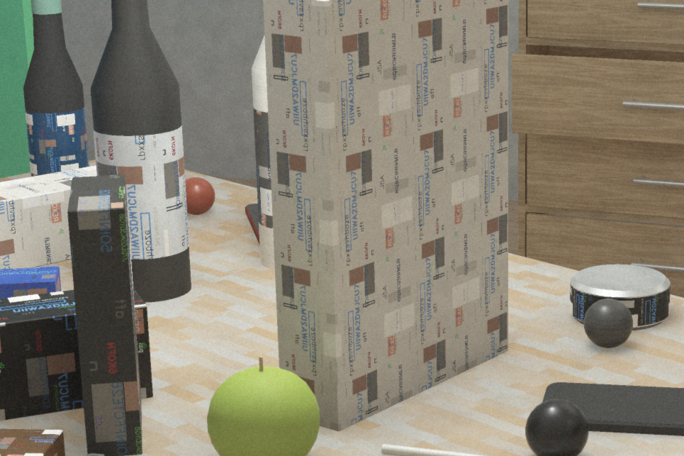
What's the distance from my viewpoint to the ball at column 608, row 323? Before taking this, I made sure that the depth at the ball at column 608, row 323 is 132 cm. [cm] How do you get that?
Depth ~ 132.0 cm (given)
Answer: 132.0 cm
